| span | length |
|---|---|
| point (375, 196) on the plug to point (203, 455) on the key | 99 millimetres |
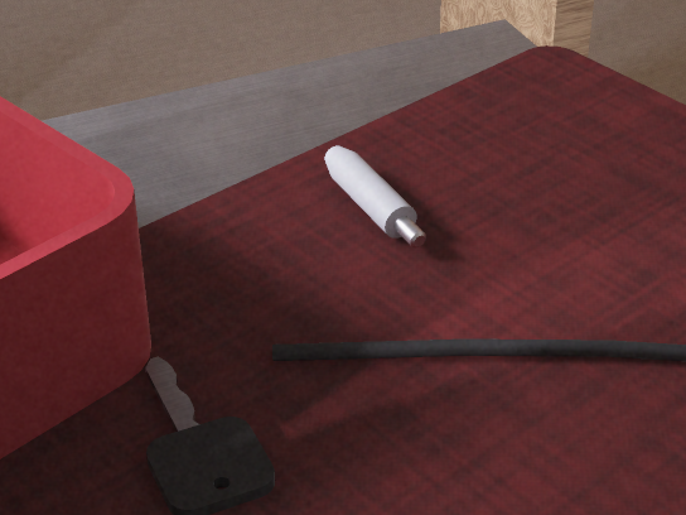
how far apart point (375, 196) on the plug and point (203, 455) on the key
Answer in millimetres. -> I get 99 millimetres.
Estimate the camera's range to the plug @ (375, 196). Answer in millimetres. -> That's 377 millimetres.
